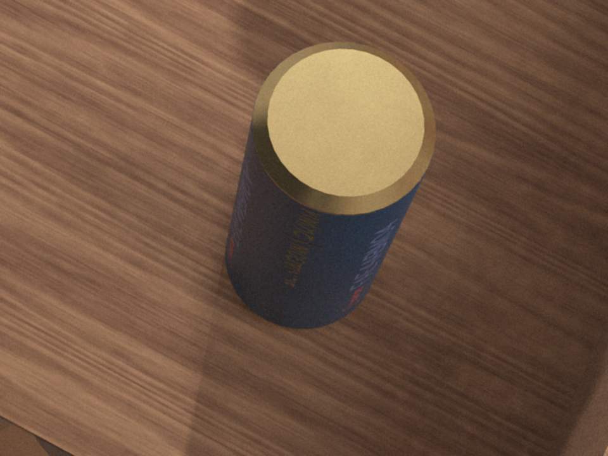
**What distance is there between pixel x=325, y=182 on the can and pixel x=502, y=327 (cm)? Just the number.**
15.5

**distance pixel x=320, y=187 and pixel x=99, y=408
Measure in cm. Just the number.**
15.1

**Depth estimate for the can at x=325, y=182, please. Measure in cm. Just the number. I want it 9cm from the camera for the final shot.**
53.1

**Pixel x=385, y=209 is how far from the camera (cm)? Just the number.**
53.8

